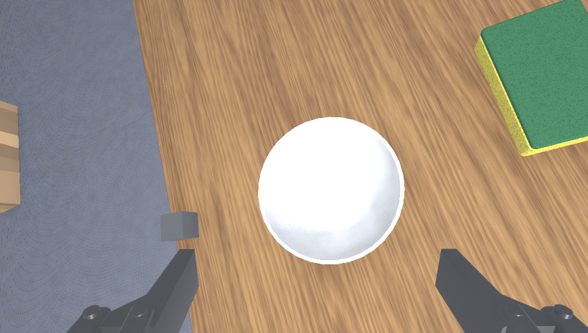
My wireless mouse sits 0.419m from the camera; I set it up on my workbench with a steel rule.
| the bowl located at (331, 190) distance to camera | 0.306m |
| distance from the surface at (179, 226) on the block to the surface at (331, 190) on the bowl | 0.163m |
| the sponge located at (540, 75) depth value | 0.247m |
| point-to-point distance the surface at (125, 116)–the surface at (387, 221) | 1.691m |
